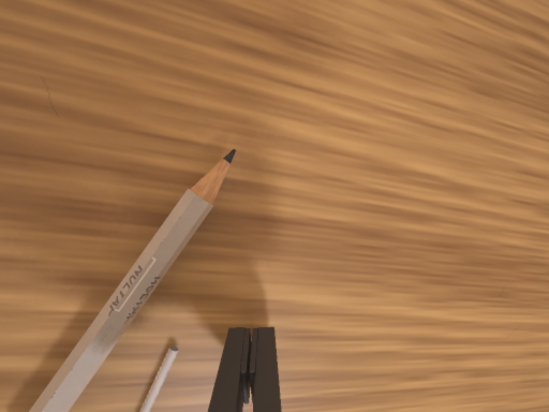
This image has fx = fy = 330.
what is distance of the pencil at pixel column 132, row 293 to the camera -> 94 mm.
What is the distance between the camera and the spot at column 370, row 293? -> 131 mm.
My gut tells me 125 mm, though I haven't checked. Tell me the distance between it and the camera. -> 131 mm.
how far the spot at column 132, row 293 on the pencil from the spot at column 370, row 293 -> 88 mm.
